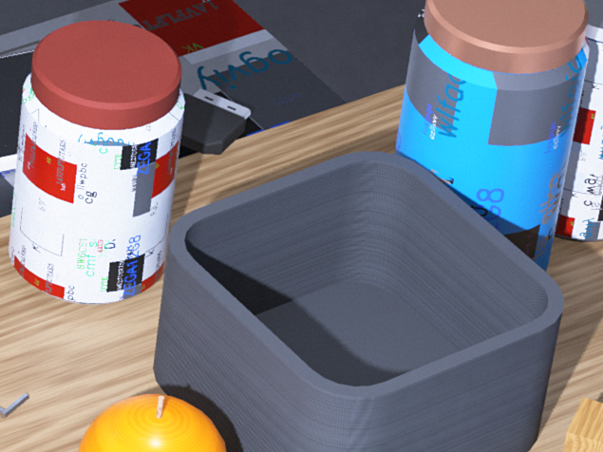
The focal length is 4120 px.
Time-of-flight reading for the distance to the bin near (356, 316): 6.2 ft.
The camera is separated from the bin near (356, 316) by 6.2 ft.
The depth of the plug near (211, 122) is 6.5 ft.
